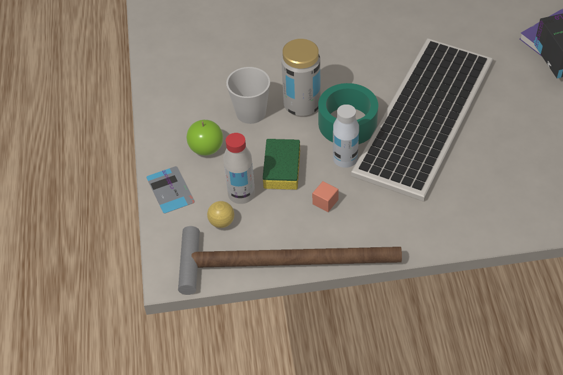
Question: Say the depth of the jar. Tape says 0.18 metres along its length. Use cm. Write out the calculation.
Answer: Physical size ~ 18.0 cm (from the question)
Edges: (300, 38), (300, 115)
Size in the image = 115 - 38 = 77 px
Focal length ~ 950 px
Depth = focal length * physical size / size in the image = 950 * 18.0 / 77 = 222.1 cm
